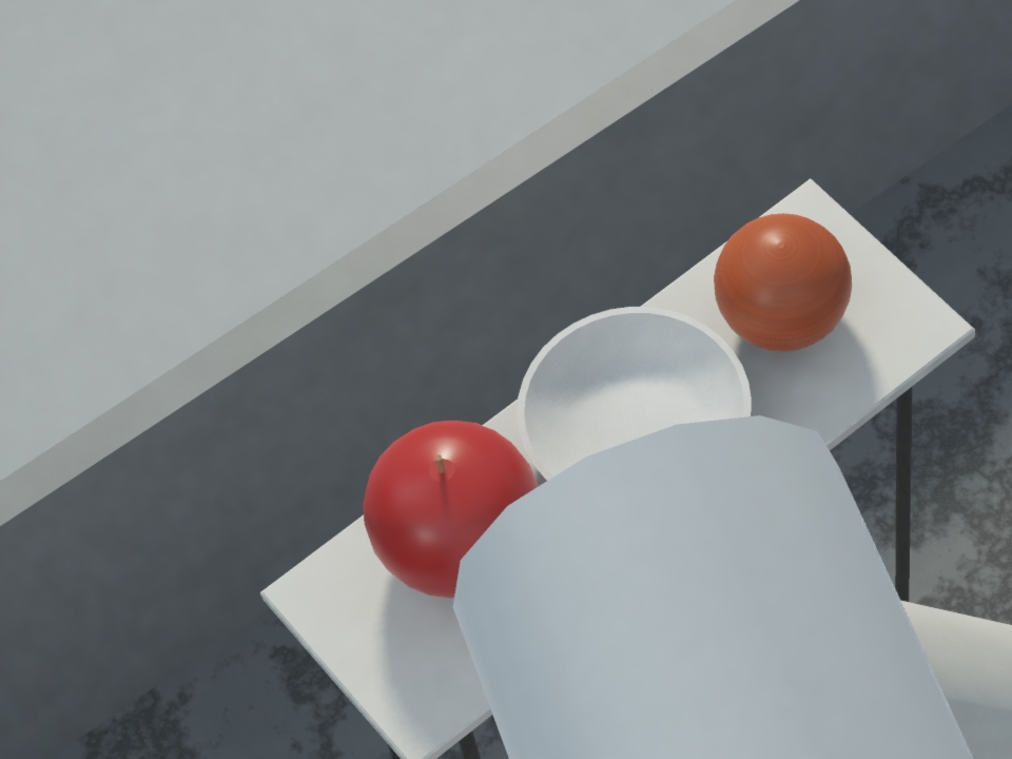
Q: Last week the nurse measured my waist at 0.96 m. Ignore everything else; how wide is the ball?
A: around 0.06 m
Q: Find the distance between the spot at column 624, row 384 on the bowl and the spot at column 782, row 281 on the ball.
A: around 0.08 m
